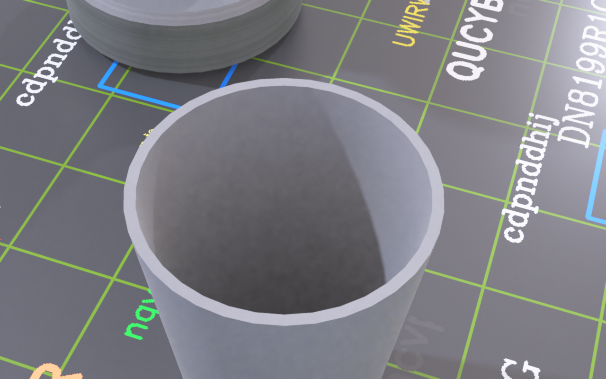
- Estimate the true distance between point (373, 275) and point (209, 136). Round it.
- 3 inches
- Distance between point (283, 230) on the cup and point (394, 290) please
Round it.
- 3 inches
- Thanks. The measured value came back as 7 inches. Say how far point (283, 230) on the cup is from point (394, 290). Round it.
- 7 inches
